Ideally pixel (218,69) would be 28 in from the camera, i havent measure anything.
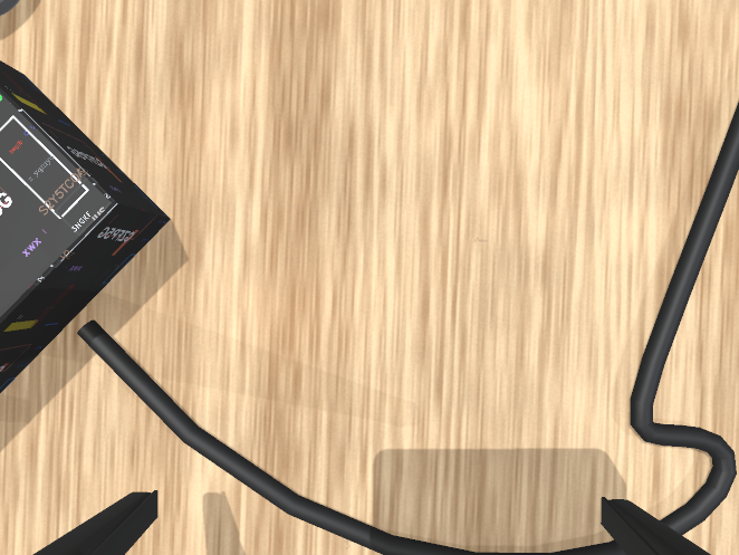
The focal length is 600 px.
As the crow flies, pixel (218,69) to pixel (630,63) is 5 in.
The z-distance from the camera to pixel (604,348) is 7 in.
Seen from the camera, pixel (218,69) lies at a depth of 8 in.
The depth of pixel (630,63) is 7 in.
